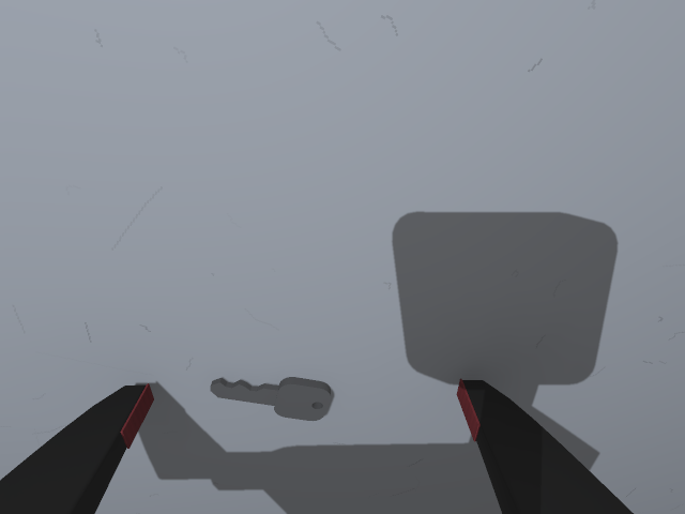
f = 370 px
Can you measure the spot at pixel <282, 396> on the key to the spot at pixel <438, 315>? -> 6.2 centimetres
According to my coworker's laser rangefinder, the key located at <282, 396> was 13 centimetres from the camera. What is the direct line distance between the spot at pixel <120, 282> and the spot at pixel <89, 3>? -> 6.8 centimetres
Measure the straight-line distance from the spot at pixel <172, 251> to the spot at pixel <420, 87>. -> 7.6 centimetres
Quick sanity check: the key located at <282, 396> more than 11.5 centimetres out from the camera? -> yes
